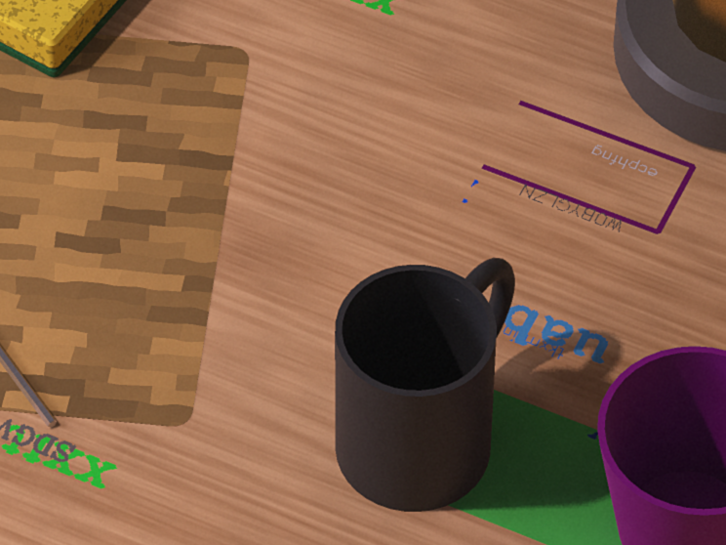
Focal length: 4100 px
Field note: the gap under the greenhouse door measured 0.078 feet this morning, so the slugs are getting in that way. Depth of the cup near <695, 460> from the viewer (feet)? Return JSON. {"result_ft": 5.9}
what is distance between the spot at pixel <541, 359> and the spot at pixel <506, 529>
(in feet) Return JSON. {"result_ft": 0.3}
